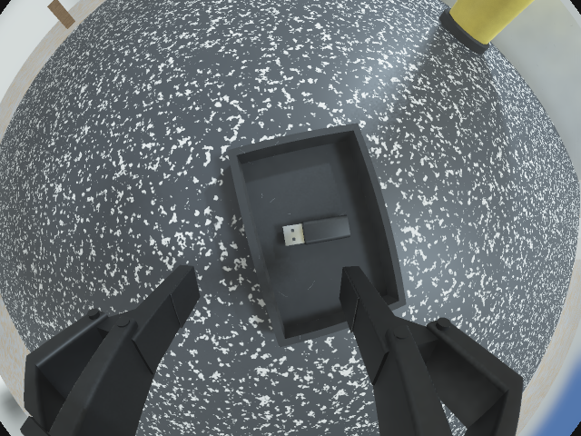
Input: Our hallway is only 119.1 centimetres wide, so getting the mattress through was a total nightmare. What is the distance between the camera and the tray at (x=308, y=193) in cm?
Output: Roughly 14.3 cm from the viewpoint.
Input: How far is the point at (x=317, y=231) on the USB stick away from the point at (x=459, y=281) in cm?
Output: roughly 13.9 cm
